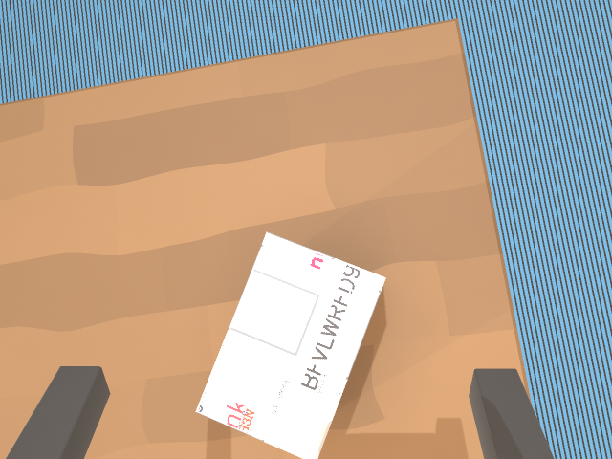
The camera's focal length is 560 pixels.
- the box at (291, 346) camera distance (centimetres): 18.2
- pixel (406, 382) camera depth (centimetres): 25.1
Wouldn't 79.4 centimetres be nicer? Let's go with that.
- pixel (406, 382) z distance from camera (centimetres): 25.1
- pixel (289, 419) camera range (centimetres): 18
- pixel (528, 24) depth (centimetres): 106.2
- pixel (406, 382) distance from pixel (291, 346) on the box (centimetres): 9
